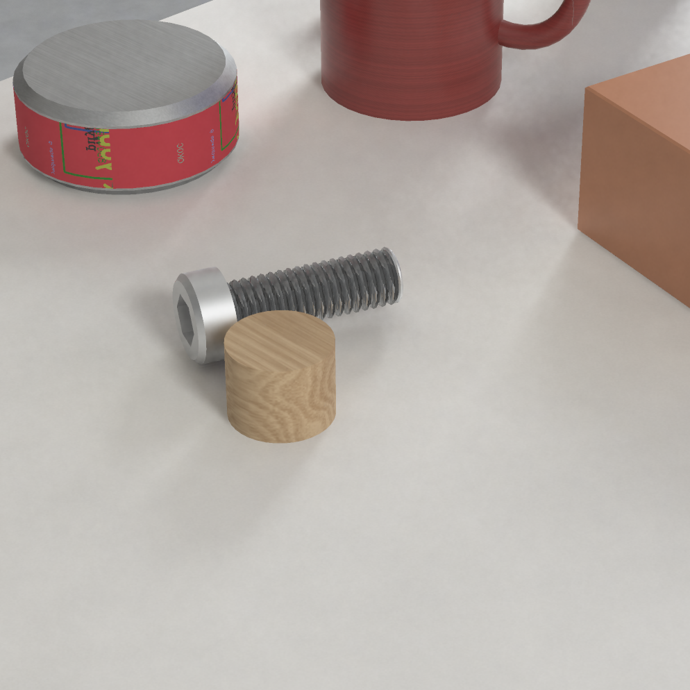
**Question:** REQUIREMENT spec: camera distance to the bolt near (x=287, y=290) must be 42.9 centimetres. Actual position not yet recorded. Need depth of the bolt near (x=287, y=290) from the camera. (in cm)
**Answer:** About 77.5 centimetres from the camera.

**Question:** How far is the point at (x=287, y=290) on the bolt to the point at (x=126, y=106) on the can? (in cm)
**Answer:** That's roughly 12.3 centimetres.

